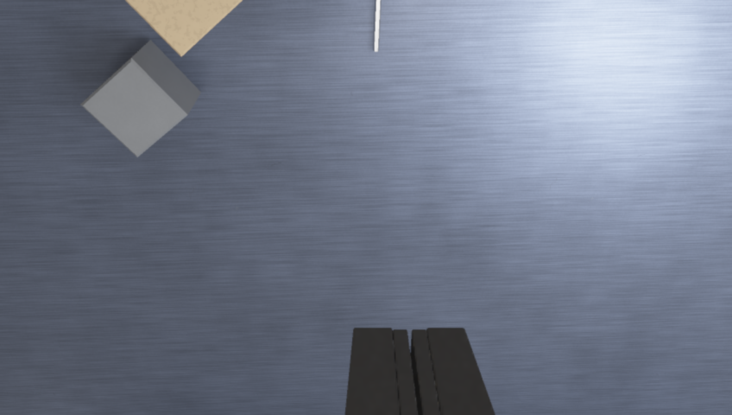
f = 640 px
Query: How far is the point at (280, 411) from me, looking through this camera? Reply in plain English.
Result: I'd estimate 423 millimeters.
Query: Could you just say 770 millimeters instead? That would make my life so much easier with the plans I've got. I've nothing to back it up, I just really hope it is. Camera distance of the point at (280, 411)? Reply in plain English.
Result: The depth is 423 millimeters.
